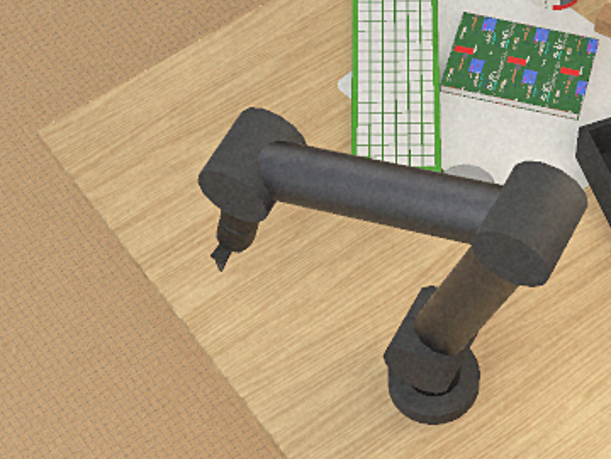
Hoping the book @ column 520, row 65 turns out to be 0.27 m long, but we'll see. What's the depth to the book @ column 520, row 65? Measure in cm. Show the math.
True size ≈ 21.1 cm
Opposite edges: (450, 51), (588, 80)
Size in the image = √((588 - 450)² + (80 - 51)²) = 141 px
Focal length ≈ 1740 px
Distance from the camera = focal length · true size / size in the image = 1740 · 21.1 / 141 = 260.4 cm
